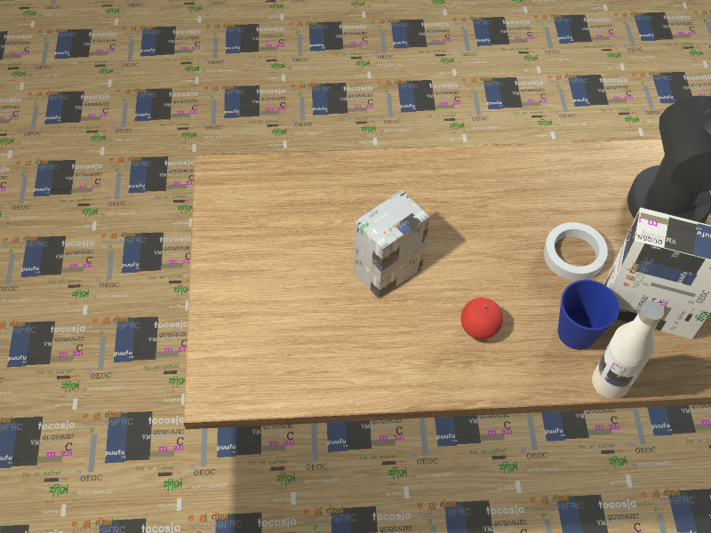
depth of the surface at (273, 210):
1.64 m.
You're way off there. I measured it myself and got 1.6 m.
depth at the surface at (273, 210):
1.6 m.
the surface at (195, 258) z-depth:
1.55 m.
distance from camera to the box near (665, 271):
1.36 m.
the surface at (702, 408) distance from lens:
2.13 m.
